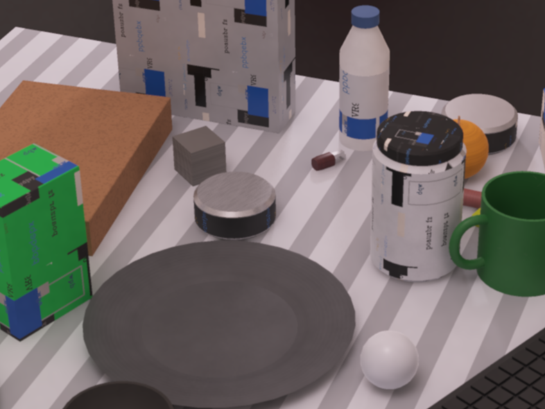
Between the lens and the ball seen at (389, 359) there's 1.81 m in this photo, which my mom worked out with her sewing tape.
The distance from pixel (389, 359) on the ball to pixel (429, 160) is 0.28 m.
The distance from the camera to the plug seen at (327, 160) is 2.27 m.
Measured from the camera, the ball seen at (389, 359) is 1.81 m away.
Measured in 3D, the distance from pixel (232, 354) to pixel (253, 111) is 0.57 m.
